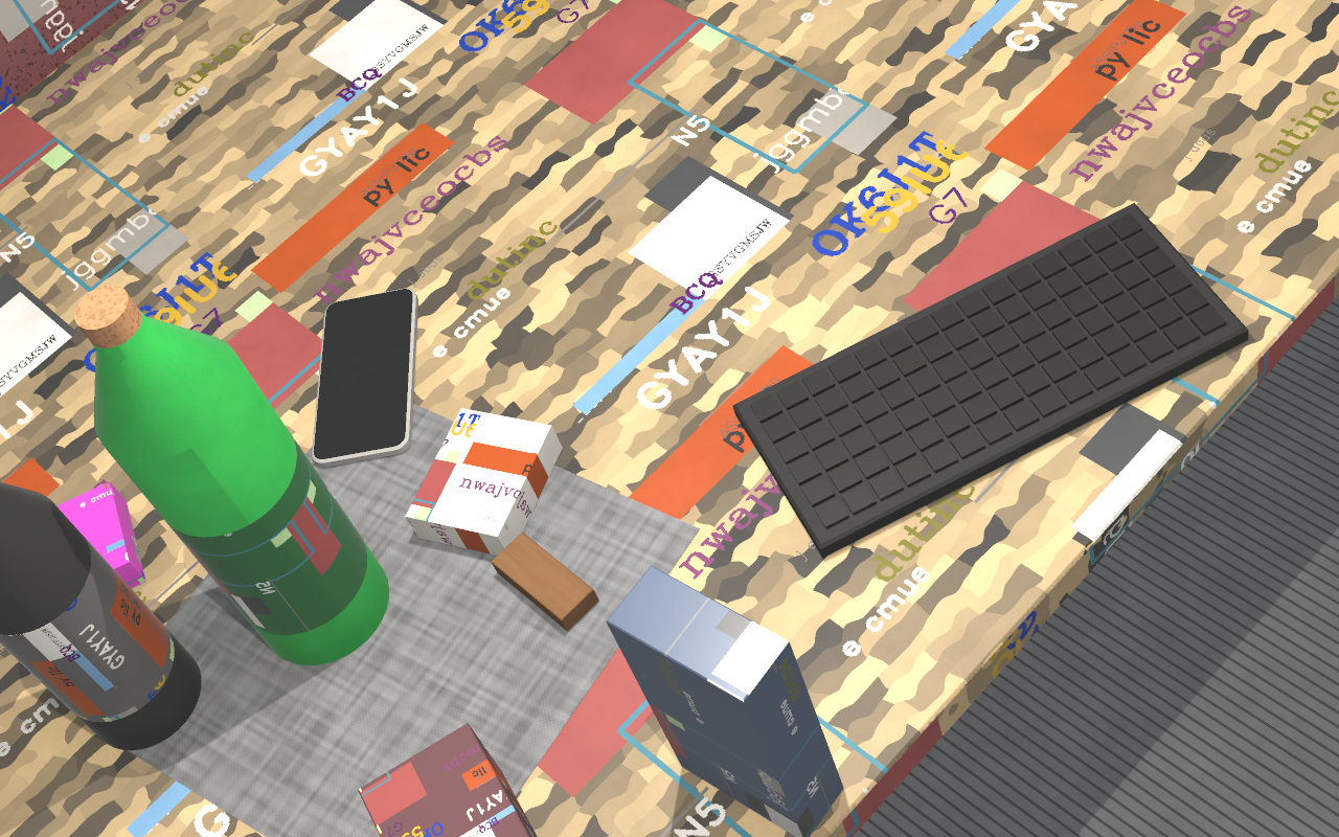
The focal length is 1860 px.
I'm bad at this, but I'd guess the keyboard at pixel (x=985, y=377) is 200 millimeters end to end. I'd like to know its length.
301 millimeters

